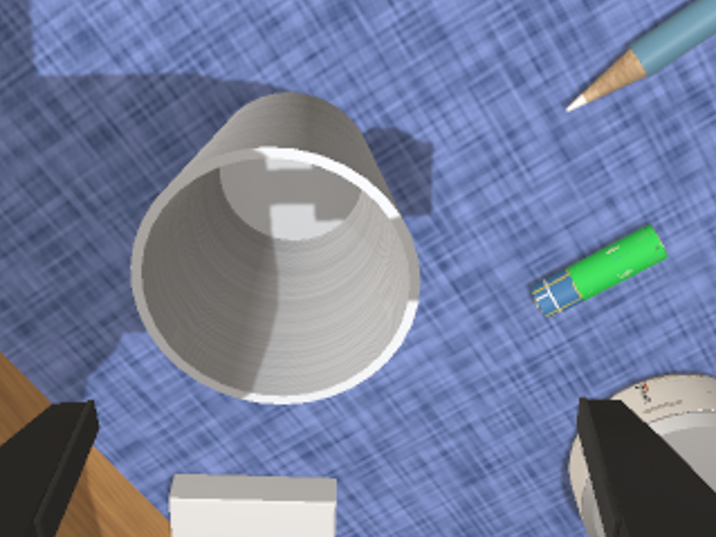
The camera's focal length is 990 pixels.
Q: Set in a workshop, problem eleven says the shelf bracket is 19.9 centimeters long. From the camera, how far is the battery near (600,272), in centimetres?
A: approx. 36.4 centimeters
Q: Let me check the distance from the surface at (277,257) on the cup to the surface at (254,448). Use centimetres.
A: approx. 10 centimeters
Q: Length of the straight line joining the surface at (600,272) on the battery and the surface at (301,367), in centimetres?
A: approx. 12.4 centimeters
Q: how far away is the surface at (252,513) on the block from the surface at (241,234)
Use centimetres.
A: approx. 12.6 centimeters
